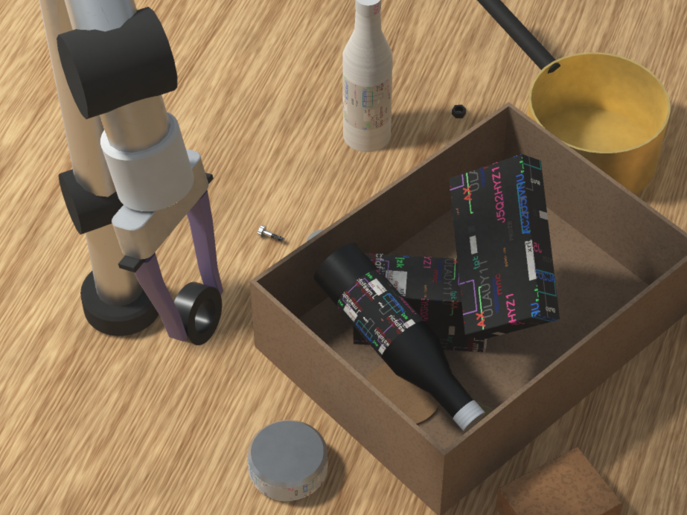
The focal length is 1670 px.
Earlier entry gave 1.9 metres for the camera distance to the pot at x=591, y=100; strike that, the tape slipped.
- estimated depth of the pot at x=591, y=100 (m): 2.11
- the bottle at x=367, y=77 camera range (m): 1.98
